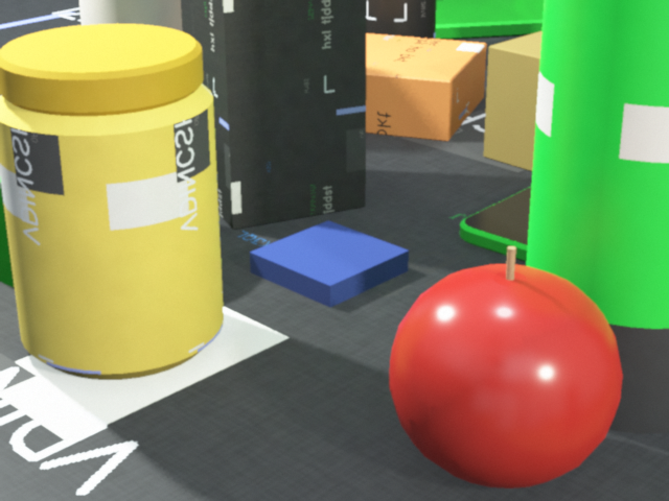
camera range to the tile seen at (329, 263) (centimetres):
50.5
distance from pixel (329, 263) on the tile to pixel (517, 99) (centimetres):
17.7
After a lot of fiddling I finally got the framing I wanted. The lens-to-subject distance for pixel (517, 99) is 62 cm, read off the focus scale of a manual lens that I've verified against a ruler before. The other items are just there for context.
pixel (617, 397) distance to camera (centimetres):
35.5
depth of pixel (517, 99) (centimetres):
62
